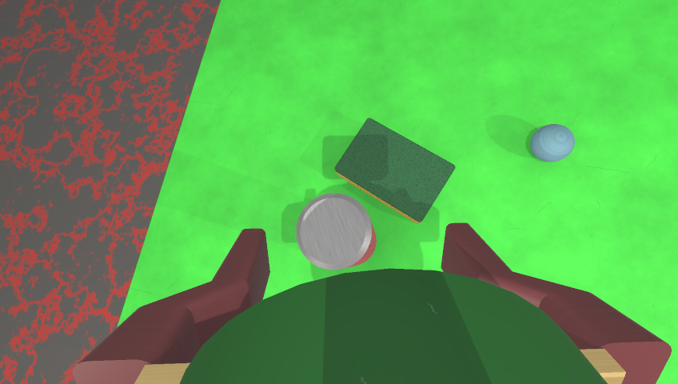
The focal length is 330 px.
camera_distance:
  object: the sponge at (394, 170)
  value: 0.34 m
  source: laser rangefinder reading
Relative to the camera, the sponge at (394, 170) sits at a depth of 0.34 m.
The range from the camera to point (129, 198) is 1.313 m.
